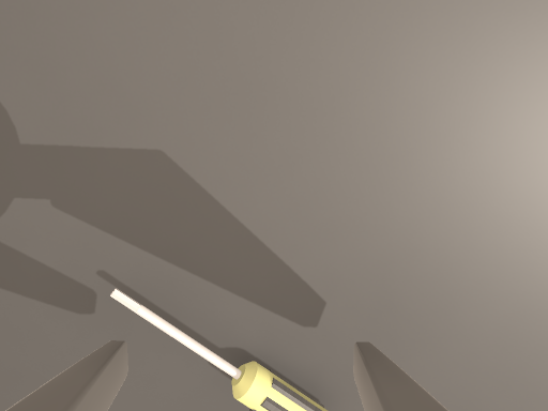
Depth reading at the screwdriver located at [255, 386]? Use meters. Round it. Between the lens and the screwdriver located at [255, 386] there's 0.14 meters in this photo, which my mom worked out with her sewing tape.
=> I'll go with the given 0.14 meters.
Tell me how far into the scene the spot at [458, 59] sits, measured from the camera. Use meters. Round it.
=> 0.1 meters.
